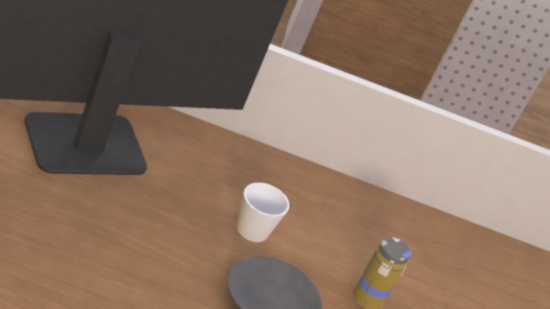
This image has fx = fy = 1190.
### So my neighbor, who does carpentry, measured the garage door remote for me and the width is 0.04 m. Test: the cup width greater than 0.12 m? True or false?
false

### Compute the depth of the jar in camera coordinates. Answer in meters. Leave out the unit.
2.12

